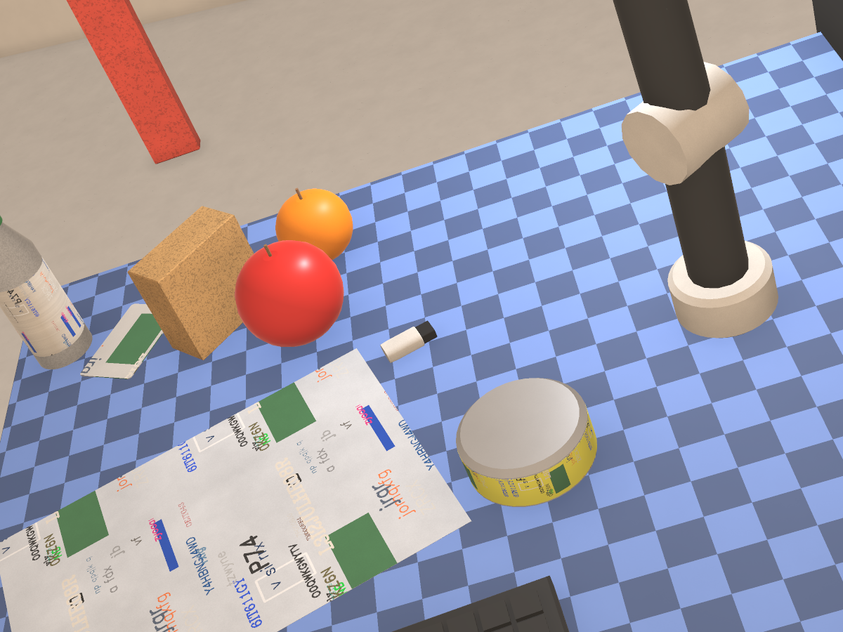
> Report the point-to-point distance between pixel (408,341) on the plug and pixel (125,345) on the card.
About 26.7cm.
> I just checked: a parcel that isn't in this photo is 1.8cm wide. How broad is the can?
Around 8.2cm across.
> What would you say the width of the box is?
It measures about 9.4cm.
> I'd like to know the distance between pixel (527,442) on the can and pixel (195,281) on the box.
I get 32.9cm.
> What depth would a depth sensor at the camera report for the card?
Close to 108cm.
